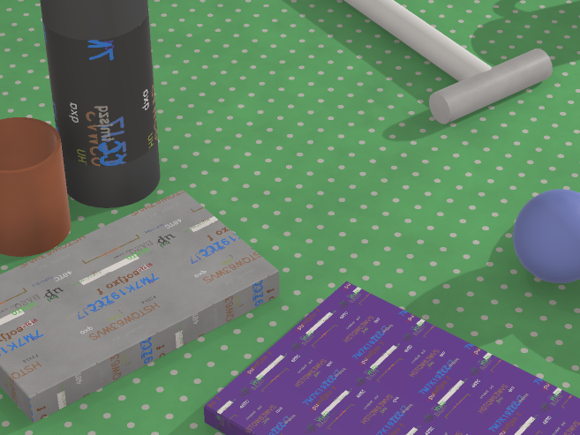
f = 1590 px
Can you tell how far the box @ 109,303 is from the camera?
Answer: 1.089 m
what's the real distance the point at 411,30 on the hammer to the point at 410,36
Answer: 0.005 m
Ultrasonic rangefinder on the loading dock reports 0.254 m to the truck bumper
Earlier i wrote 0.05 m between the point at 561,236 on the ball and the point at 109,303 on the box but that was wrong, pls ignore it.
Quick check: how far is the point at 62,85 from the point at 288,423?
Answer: 0.312 m
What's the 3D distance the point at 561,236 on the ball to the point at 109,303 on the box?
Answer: 0.314 m
